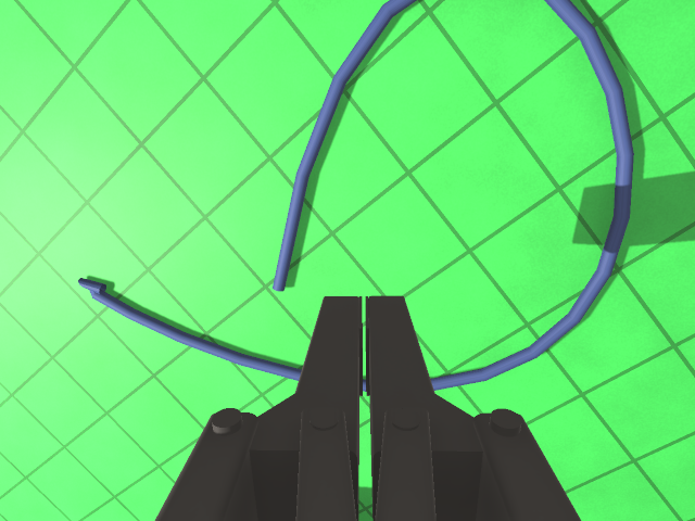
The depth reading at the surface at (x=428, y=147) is 6.7 inches.
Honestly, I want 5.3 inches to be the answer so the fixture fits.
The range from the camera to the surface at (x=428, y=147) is 6.7 inches.
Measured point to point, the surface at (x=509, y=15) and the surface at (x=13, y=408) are 11.8 inches apart.
